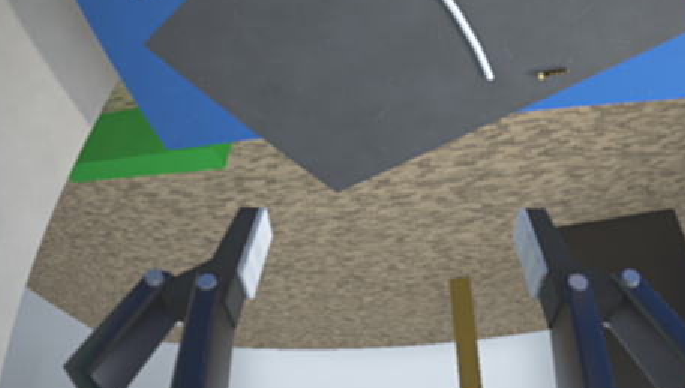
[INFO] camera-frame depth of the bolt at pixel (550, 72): 15.7 inches
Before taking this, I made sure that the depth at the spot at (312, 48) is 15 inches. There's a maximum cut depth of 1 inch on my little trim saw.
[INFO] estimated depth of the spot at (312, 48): 15 inches
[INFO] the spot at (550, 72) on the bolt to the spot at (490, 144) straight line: 55.4 inches
